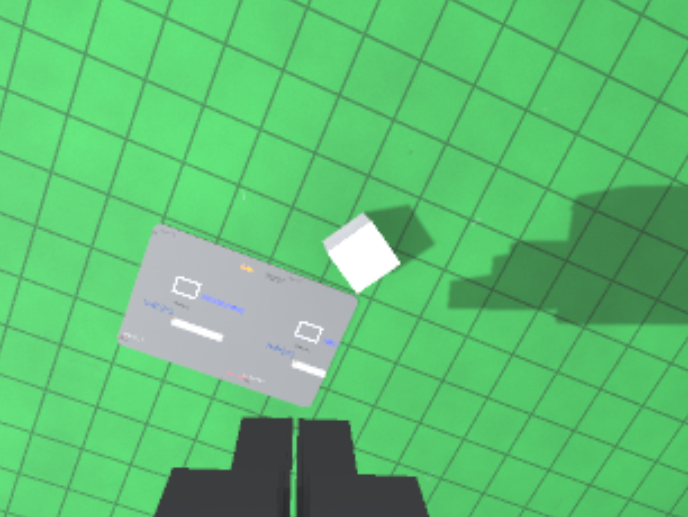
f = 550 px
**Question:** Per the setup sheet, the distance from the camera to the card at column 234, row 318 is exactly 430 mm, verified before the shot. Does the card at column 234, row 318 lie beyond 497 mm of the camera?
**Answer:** no

